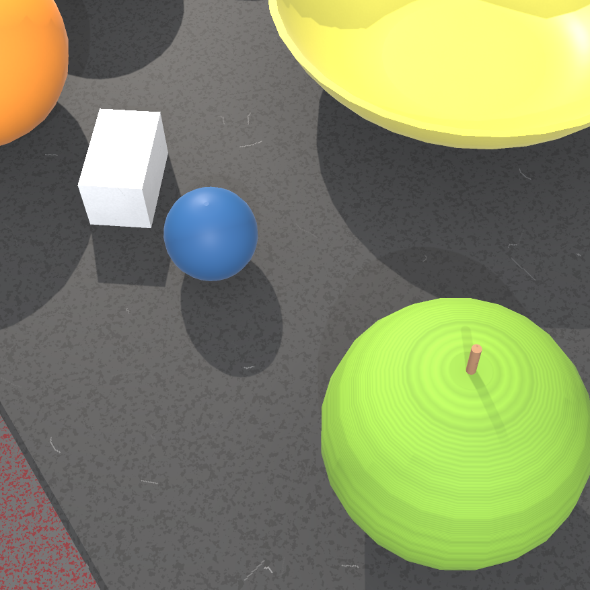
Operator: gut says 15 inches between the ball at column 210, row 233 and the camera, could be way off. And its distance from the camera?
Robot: Roughly 12 inches
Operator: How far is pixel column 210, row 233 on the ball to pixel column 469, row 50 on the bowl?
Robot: Roughly 6 inches
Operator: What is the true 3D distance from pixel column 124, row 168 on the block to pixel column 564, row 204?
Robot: Roughly 6 inches
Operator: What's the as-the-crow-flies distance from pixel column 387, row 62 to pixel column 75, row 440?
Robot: Roughly 8 inches
